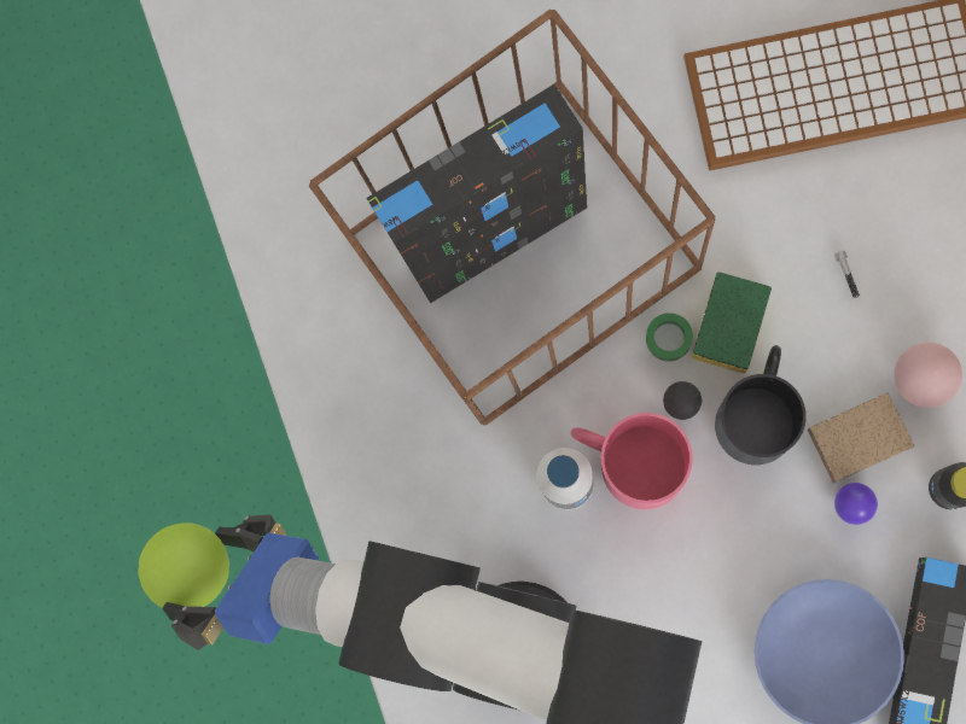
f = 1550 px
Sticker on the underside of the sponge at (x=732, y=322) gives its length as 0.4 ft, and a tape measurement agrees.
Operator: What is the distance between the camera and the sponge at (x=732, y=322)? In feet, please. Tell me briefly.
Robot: Depth: 6.8 ft.
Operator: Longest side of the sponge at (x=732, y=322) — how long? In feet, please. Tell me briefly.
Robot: It's 0.4 ft, as stated.
